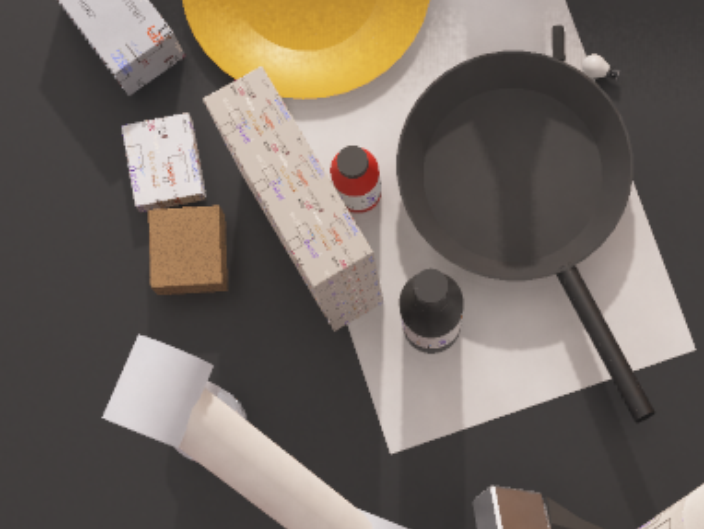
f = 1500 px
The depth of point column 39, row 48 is 1.6 m.
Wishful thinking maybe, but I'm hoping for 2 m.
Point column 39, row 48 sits 1.6 m from the camera.
